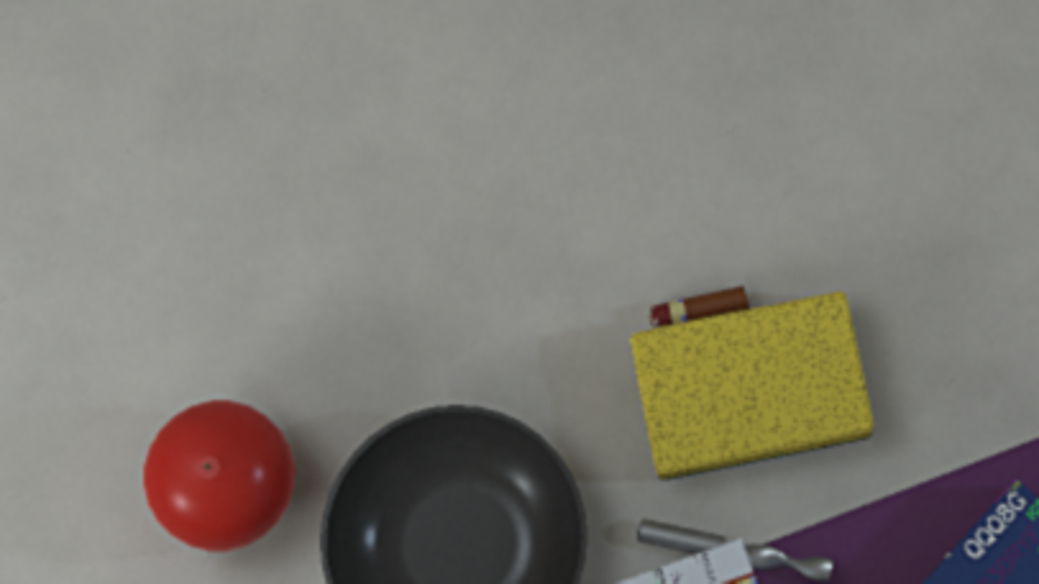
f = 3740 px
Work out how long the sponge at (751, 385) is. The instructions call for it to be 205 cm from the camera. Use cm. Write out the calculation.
Distance from the camera ≈ 188.1 cm
Endpoints: (643, 408), (858, 363)
Size in pixels = √((858 − 643)² + (408 − 363)²) = 220 px
Actual size = distance from the camera × size in pixels / focal length = 188.1 × 220 / 3740 = 11.1 cm
